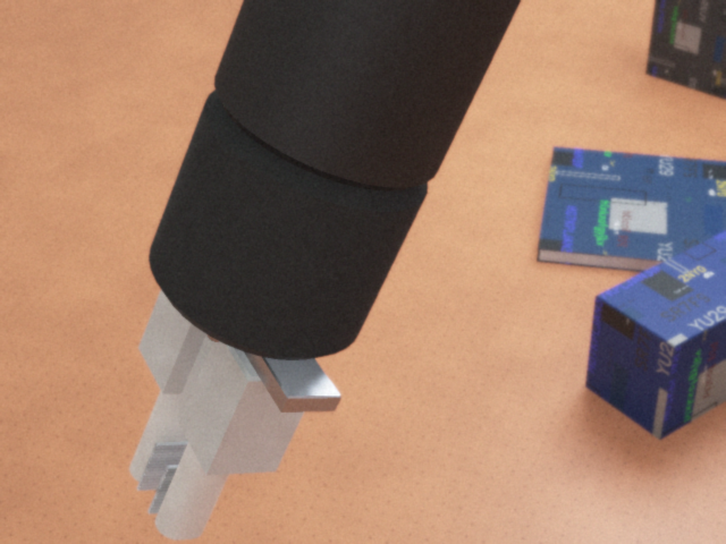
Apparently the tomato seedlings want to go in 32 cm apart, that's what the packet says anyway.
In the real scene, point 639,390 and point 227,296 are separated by 49 cm, point to point.
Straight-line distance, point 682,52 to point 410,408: 51.1 cm.
